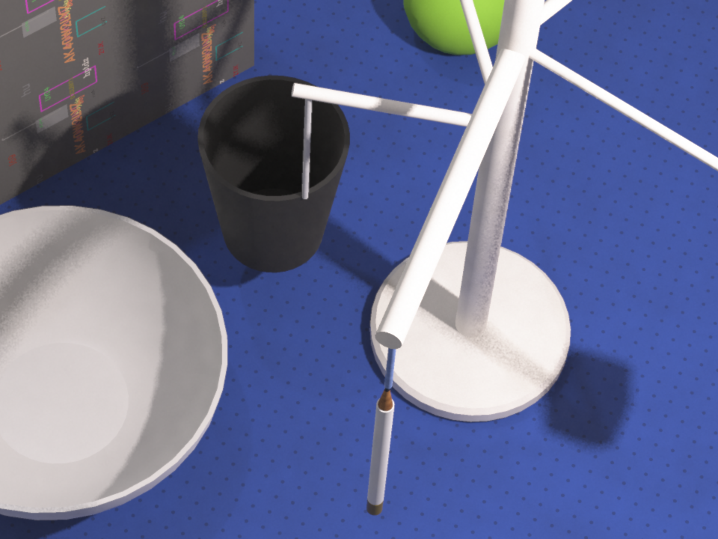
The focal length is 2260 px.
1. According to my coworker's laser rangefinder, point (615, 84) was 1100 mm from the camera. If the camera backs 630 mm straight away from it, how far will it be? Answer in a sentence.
Going by the figure you gave, it's 1730 mm.
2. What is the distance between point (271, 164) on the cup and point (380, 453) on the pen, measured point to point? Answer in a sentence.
The Euclidean distance from point (271, 164) on the cup to point (380, 453) on the pen measures 203 mm.
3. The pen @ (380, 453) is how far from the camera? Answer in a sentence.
The pen @ (380, 453) sits 844 mm from the camera.
